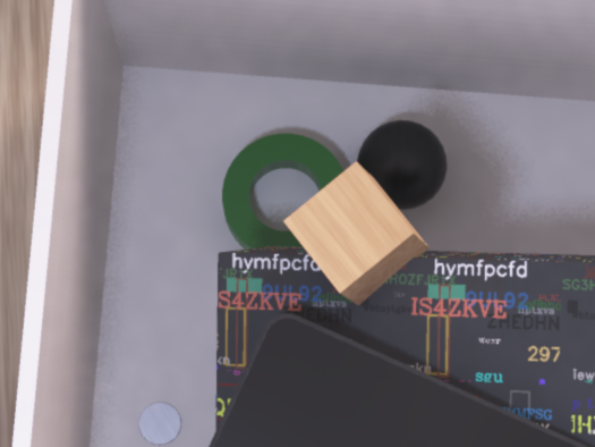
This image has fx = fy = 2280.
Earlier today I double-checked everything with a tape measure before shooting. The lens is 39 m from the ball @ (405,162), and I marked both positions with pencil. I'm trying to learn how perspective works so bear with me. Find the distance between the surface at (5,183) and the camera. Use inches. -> 40.6 inches.
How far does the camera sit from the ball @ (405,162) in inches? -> About 39 inches, going by the photo. Is 39 m a typo?
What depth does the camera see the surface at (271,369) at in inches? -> 33.7 inches.
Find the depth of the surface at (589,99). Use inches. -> 40.6 inches.
